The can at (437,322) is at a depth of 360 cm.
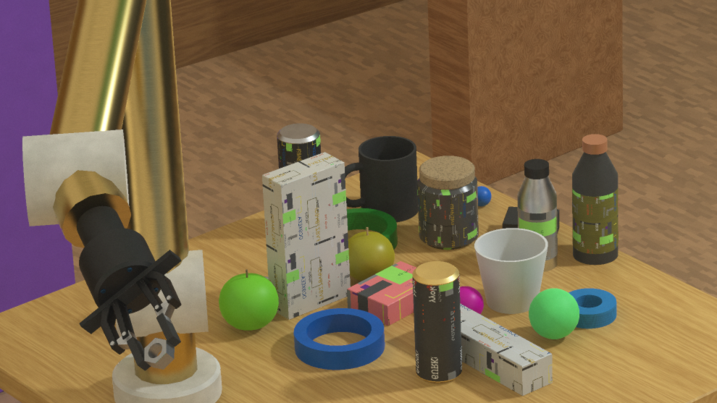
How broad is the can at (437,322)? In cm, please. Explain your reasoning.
Distance from the camera ≈ 360.0 cm (your figure)
Endpoints: (414, 323), (460, 321)
Size in the image = √((460 - 414)² + (323 - 321)²) = 46 px
Focal length ≈ 3200 px
Physical size = distance from the camera · size in the image / focal length = 360.0 · 46 / 3200 = 5.2 cm
